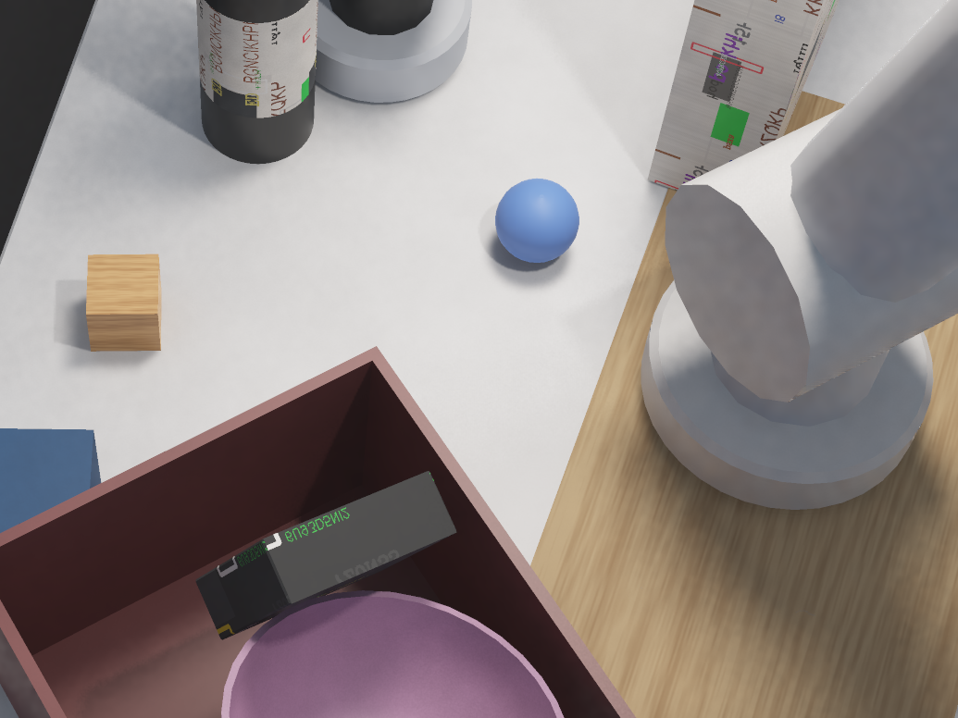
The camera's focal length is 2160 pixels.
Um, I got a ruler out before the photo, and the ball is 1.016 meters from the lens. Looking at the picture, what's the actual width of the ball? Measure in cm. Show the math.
Depth ≈ 101.6 cm (as stated)
Opposite edges: (495, 220), (578, 220)
Apparent size = 578 - 495 = 83 px
True size = depth × apparent size / focal length = 101.6 × 83 / 2160 = 3.9 cm
